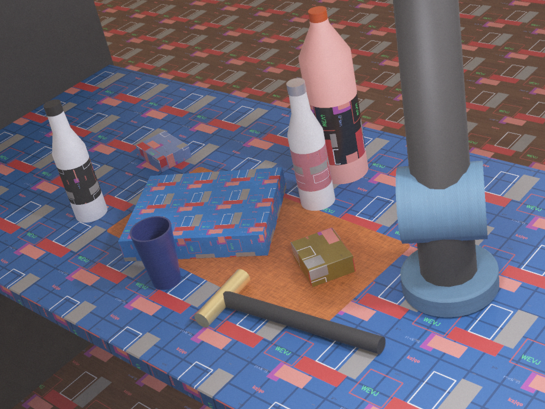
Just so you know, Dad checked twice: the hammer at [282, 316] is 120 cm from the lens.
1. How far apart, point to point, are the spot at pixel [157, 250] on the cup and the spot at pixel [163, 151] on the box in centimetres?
37.1 cm
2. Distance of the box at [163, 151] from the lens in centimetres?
161.3 cm
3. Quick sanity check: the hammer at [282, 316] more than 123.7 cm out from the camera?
no
